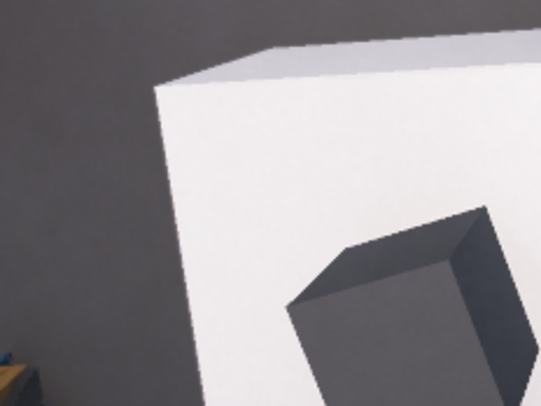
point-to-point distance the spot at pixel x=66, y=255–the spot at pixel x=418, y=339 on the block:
17.3 centimeters
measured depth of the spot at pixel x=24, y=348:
33.7 centimeters
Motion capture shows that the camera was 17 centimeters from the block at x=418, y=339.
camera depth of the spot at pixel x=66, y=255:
31.7 centimeters
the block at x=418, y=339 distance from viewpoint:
17 centimeters
